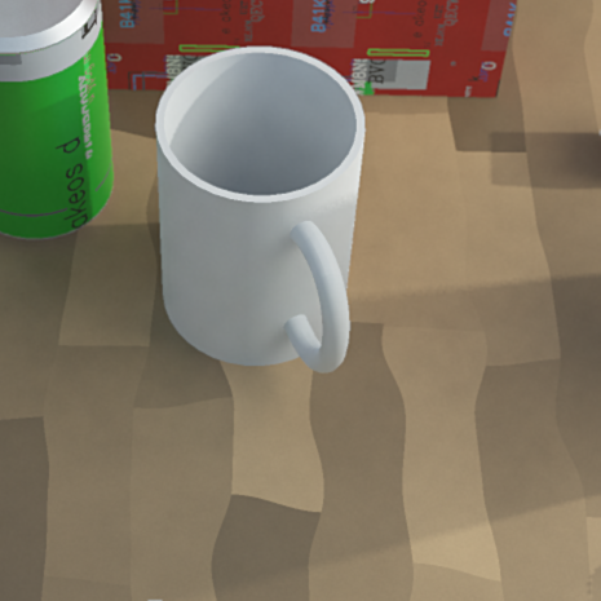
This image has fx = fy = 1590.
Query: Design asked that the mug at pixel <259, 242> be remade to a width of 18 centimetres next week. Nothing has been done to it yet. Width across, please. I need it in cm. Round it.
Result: Around 7 centimetres, I'd say.
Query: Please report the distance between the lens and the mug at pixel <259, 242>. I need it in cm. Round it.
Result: About 59 centimetres from the camera.
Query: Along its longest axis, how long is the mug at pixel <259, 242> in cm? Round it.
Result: close to 13 centimetres
